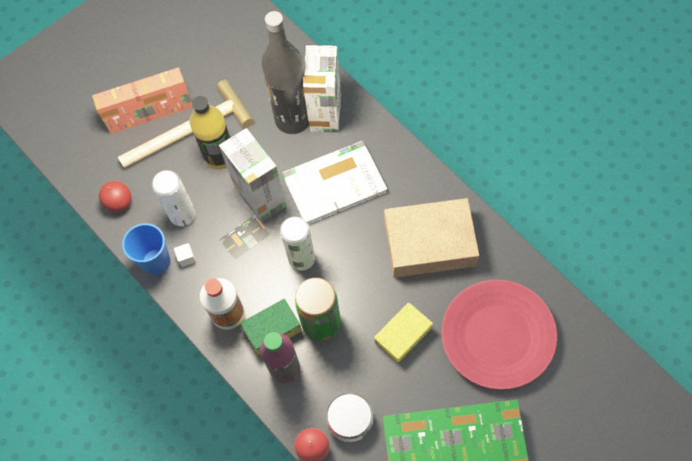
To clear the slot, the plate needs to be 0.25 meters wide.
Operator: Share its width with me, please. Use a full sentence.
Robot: The span of the plate from edge to edge is 0.21 meters.
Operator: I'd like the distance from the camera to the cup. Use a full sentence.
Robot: Seen from the camera, the cup lies at a depth of 1.56 meters.
